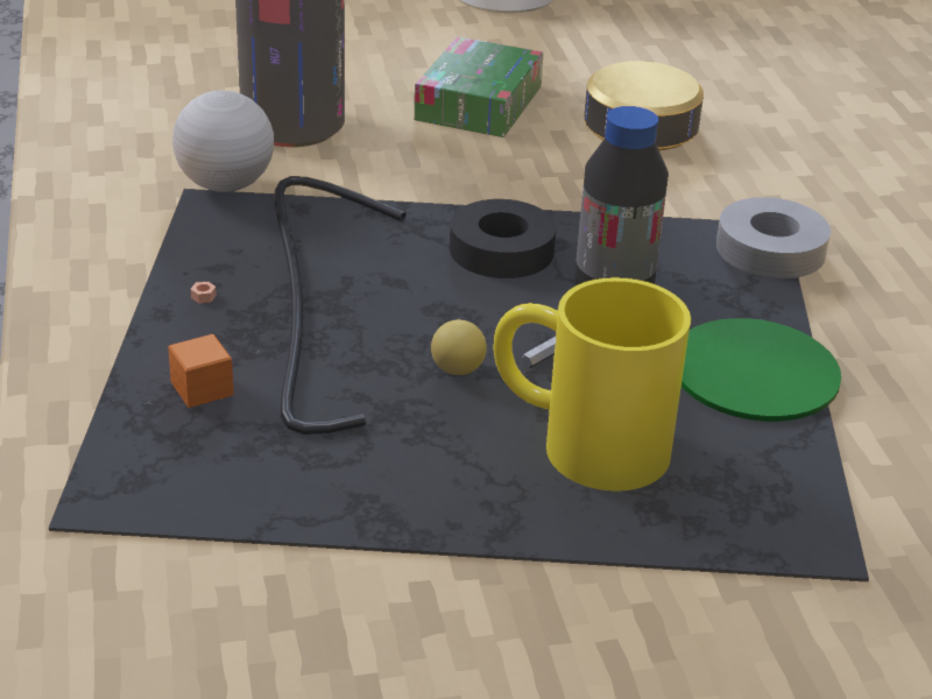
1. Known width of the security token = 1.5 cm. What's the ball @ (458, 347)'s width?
about 3.1 cm
